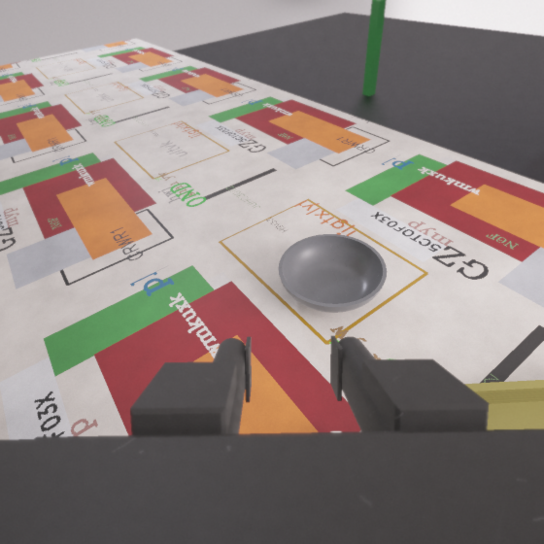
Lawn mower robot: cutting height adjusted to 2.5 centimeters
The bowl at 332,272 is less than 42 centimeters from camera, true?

yes

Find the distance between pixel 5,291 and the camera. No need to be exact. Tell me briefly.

About 33 centimeters.

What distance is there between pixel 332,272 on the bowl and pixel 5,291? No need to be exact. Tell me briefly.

That's roughly 30 centimeters.

